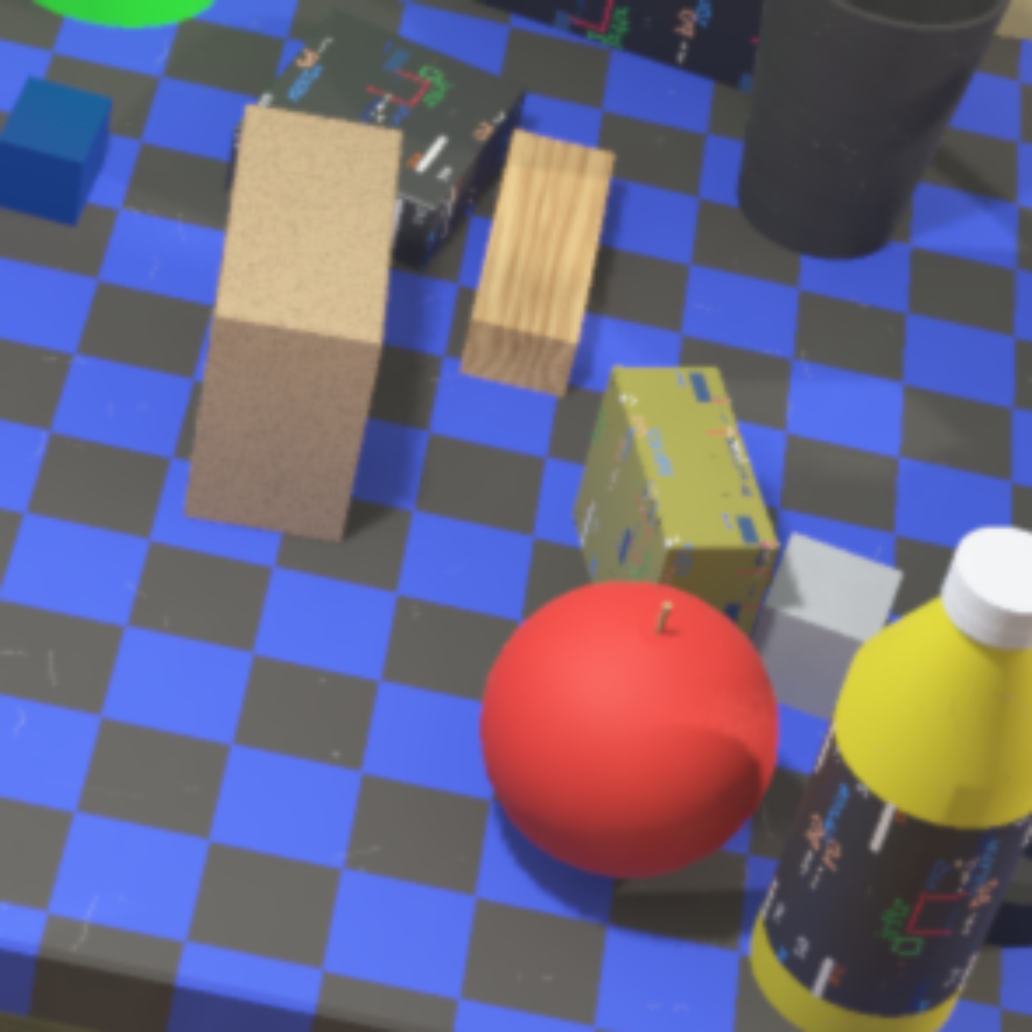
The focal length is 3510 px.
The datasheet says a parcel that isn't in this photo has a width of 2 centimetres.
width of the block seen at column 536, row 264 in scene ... 3.4 centimetres
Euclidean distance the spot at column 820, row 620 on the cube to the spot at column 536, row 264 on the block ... 18.1 centimetres
